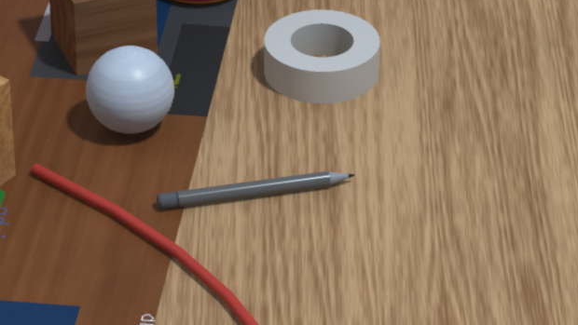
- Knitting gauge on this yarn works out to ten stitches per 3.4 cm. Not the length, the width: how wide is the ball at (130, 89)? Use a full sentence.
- The ball at (130, 89) has a width of 4.2 cm.
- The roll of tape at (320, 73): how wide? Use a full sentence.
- The width of the roll of tape at (320, 73) is 5.8 cm.
